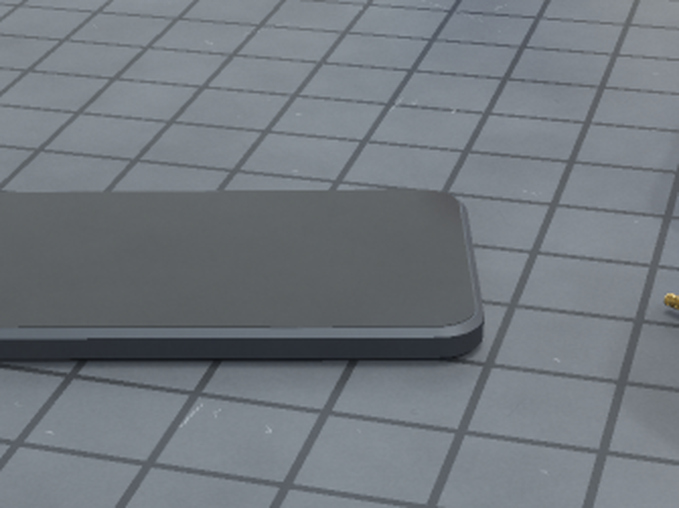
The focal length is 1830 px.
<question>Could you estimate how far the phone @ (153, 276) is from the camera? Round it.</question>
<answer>~41 cm</answer>
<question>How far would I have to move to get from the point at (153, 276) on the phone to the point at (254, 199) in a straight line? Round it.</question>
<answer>~5 cm</answer>
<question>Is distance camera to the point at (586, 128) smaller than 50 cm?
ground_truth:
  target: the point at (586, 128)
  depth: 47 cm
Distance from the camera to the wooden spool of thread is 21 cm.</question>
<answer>yes</answer>
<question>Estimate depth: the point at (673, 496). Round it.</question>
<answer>~32 cm</answer>
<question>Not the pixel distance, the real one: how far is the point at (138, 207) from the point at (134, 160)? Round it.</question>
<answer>~5 cm</answer>
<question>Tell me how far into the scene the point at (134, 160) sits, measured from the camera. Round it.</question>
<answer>~45 cm</answer>
